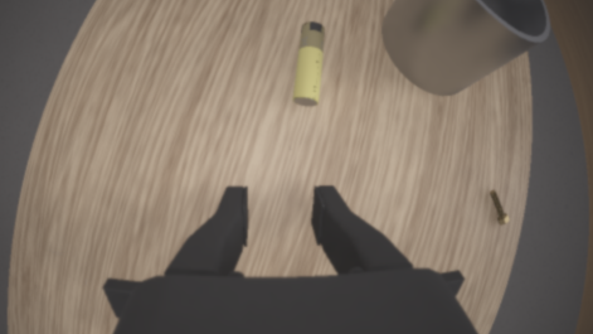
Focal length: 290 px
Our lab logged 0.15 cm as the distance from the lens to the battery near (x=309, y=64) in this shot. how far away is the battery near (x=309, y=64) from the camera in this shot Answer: It looks closer to 0.151 m, so I'd double-check that 0.15 cm.
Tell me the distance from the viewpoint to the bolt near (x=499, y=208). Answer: 0.164 m
